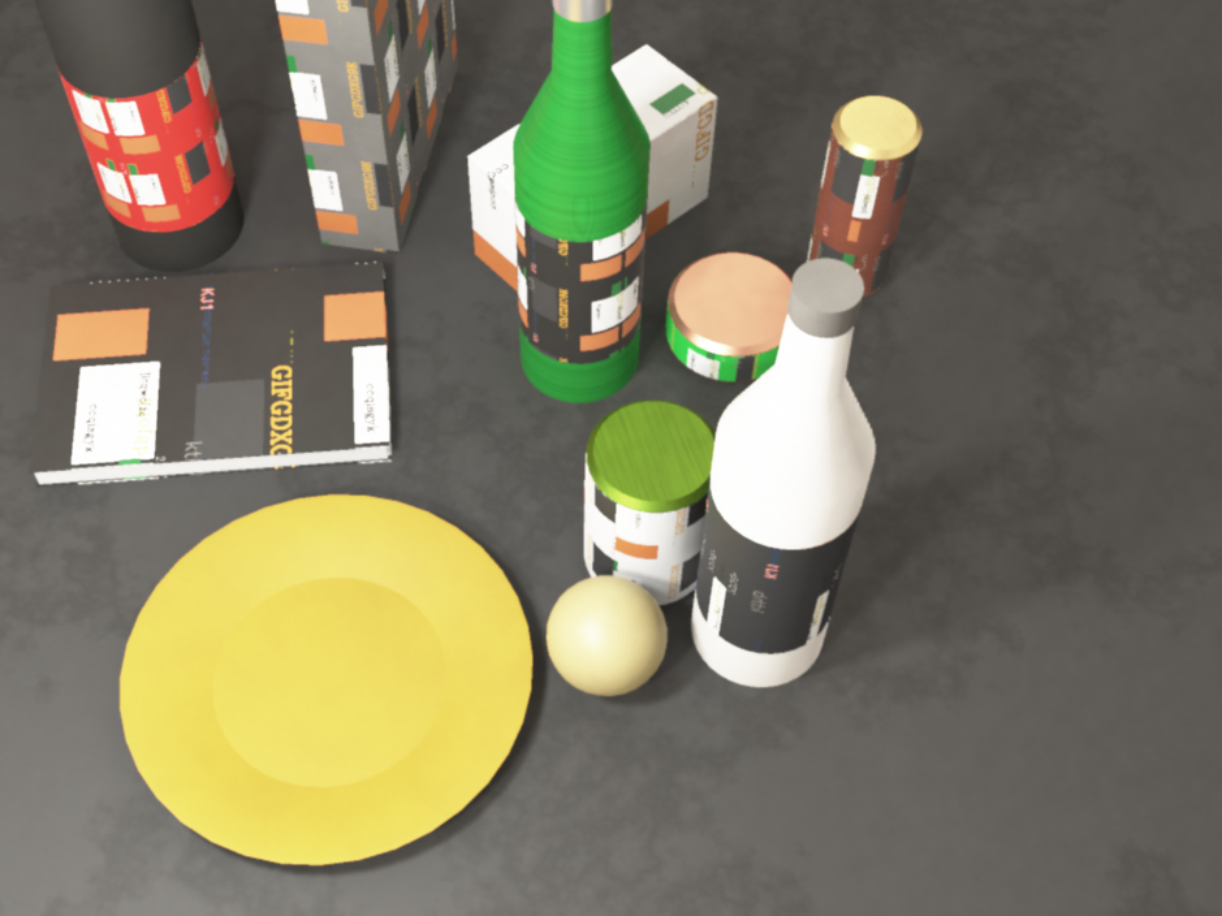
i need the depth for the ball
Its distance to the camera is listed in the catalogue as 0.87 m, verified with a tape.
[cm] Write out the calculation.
Distance from the camera = 87.0 cm, as given
Answer: 87.0 cm
